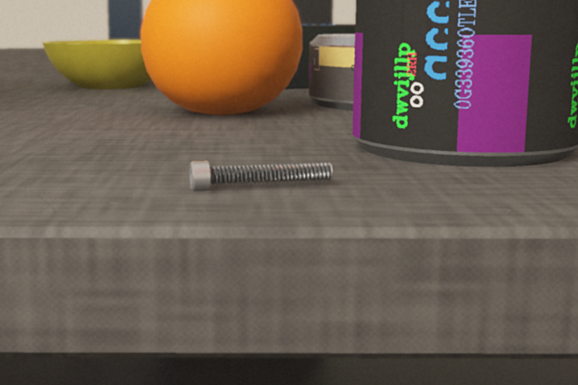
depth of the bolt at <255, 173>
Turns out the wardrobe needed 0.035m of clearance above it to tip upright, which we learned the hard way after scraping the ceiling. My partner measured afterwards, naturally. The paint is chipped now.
0.22m
